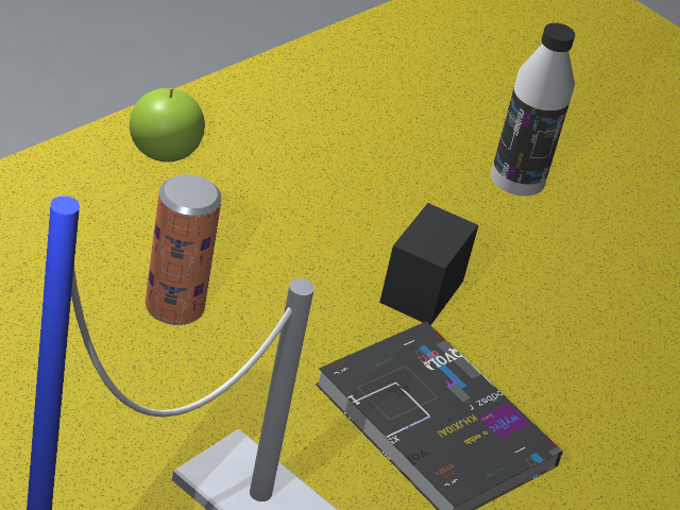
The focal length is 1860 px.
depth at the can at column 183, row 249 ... 5.1 feet.
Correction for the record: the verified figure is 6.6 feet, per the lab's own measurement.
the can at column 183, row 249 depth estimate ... 6.6 feet.
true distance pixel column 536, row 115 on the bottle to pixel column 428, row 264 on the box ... 1 foot.
